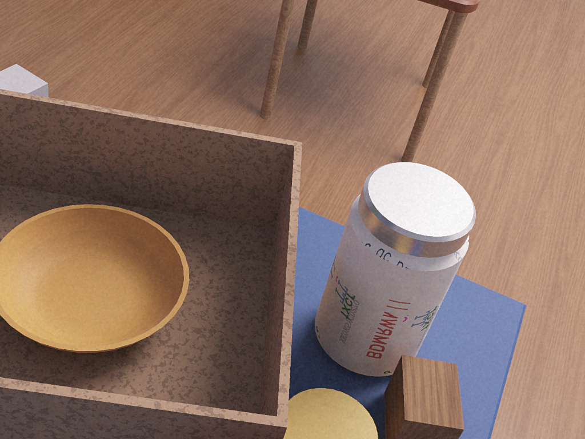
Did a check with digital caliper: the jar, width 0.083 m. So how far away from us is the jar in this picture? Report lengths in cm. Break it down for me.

True size = 8.3 cm (as stated)
Edges: (339, 243), (445, 294)
Size in pixels = √((445 − 339)² + (294 − 243)²) = 118 px
Focal length ≈ 800 px
Distance from the camera = focal length × true size / size in pixels = 800 × 8.3 / 118 = 56.3 cm
